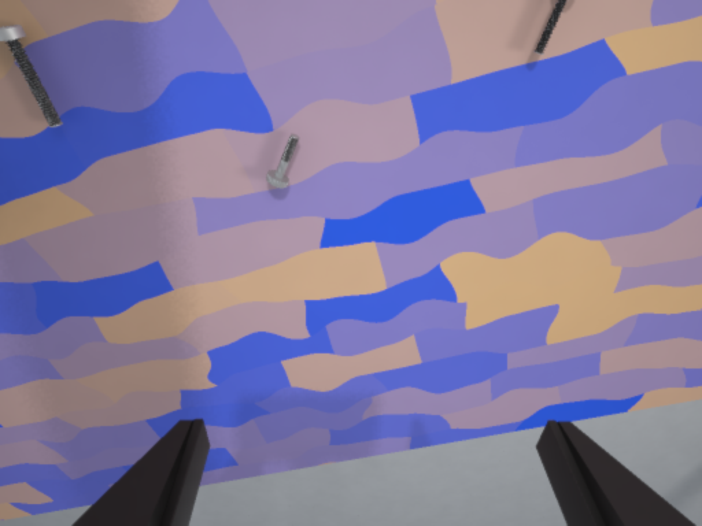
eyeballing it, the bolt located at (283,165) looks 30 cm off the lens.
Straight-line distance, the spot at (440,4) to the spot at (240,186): 10.6 cm.
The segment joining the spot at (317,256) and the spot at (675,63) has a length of 16.6 cm.
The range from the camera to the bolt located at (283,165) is 17.8 cm.
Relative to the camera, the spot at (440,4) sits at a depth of 15.3 cm.
